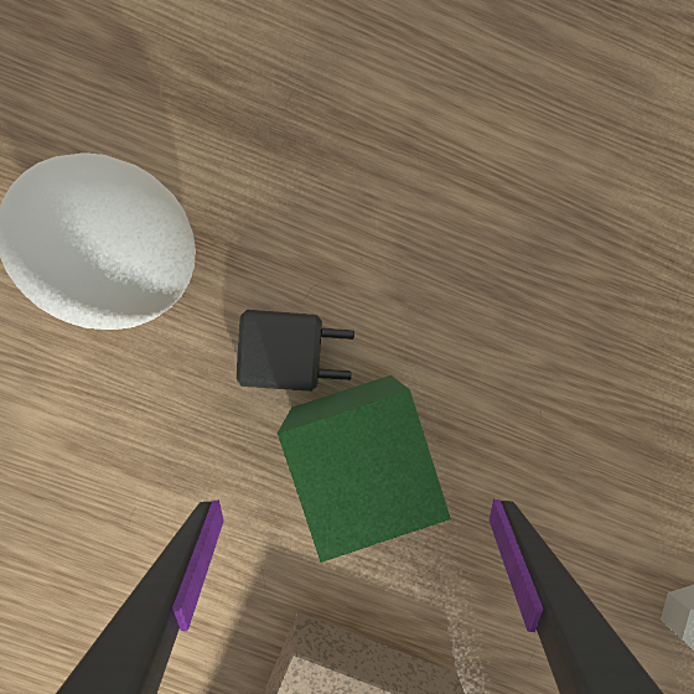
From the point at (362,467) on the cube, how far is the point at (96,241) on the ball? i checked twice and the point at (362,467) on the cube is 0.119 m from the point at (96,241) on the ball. 0.119 m
